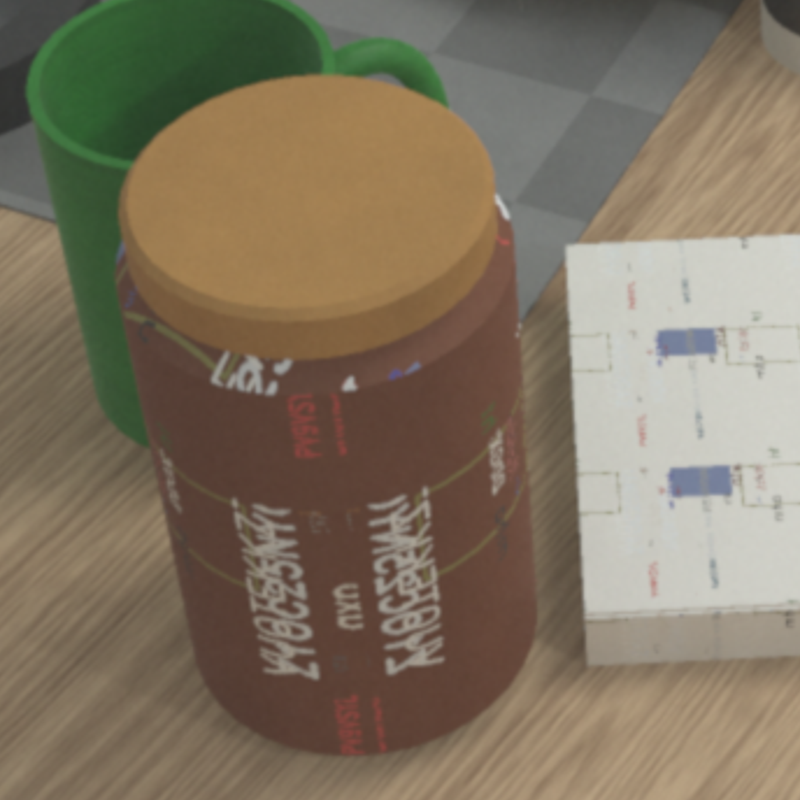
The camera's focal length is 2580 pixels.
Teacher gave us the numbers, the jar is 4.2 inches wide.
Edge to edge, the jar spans 4.2 inches.
